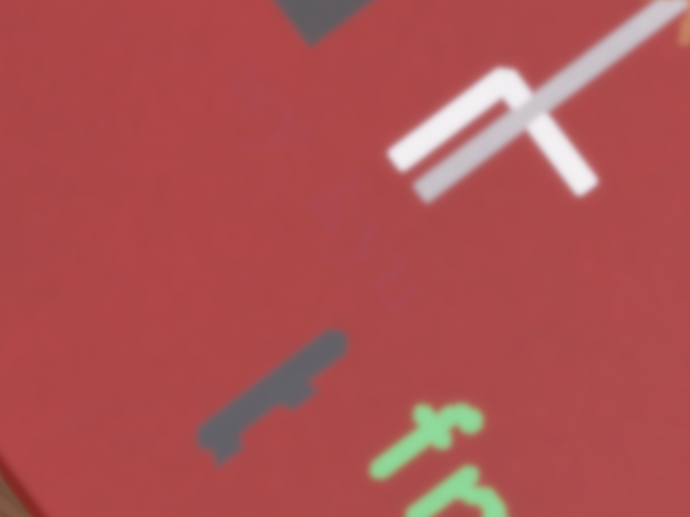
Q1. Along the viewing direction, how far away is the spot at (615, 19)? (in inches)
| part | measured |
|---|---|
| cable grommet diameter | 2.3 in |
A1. ~6.9 in.

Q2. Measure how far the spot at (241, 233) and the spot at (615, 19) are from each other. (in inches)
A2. ~1 in.

